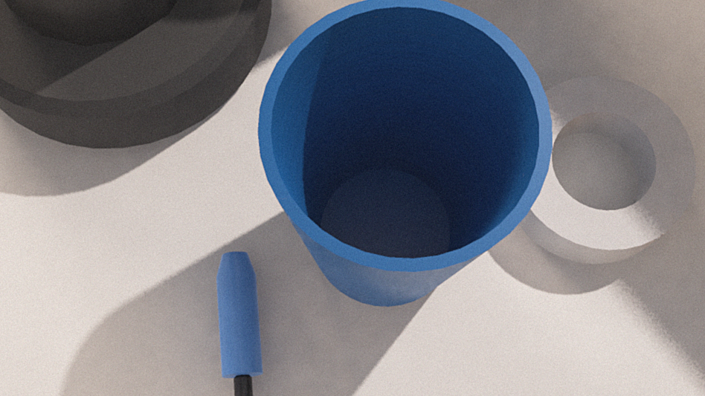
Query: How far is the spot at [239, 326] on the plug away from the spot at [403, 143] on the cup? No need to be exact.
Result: Approx. 7 centimeters
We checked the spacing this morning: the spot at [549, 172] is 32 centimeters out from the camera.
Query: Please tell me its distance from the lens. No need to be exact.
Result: 32 centimeters
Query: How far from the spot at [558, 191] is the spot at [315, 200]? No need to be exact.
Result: Approx. 8 centimeters
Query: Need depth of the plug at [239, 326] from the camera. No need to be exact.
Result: Approx. 31 centimeters
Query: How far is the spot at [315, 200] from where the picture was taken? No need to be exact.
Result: Approx. 31 centimeters
